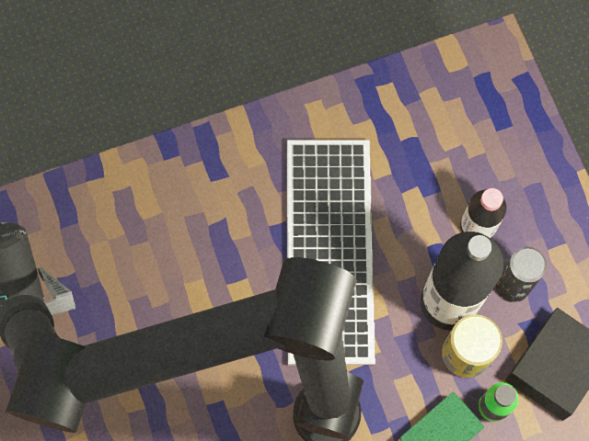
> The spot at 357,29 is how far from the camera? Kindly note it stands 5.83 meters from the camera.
5.83 meters.
